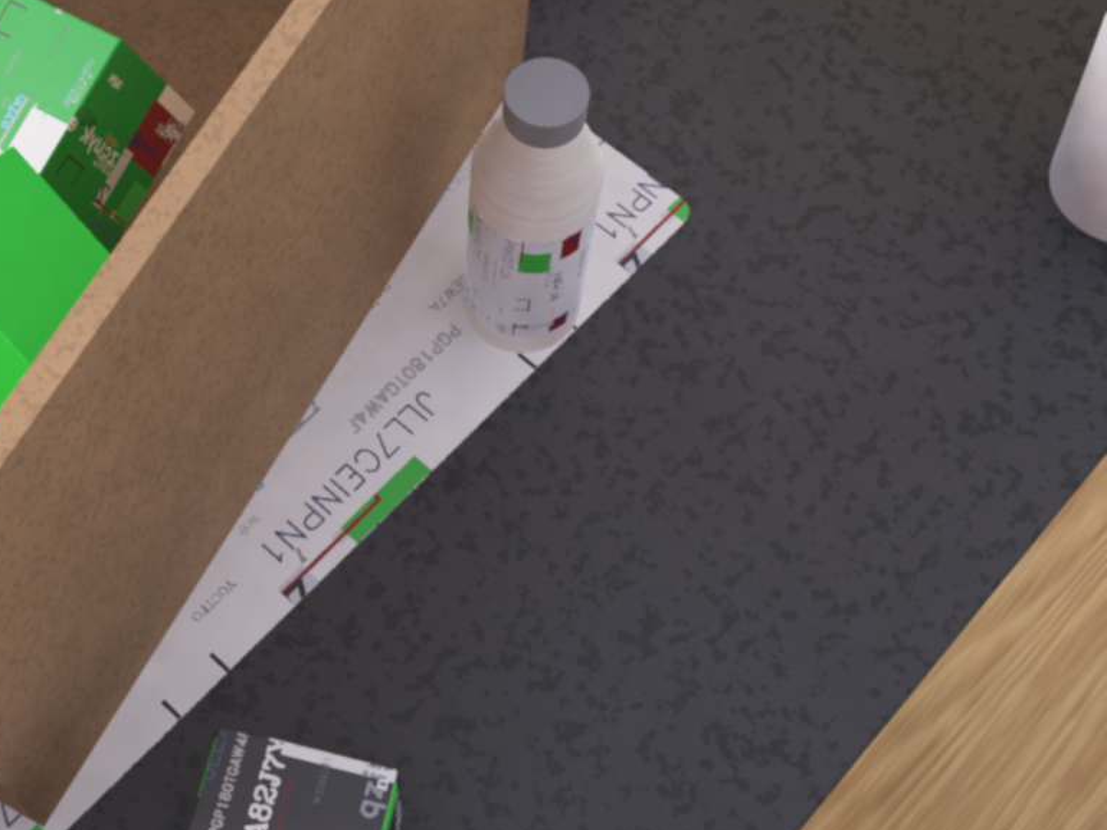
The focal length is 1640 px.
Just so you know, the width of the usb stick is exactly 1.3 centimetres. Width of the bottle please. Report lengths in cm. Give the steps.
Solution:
Depth: about 61.9 cm
Edges: (470, 201), (597, 209)
Apparent span = sqrt((597 - 470)^2 + (209 - 201)^2) = 127 px
Real span = depth * apparent span / focal length = 61.9 * 127 / 1640 = 4.8 cm
